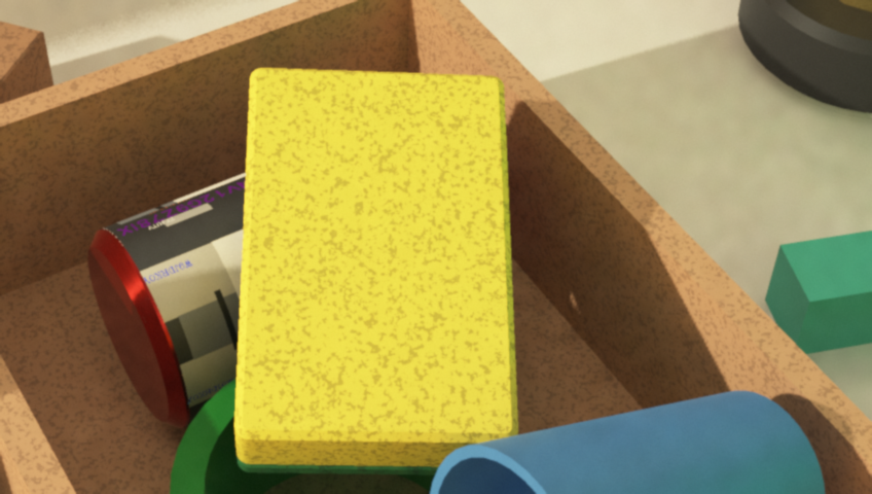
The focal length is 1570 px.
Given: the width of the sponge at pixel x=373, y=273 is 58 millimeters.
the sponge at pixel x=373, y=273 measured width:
58 millimeters.
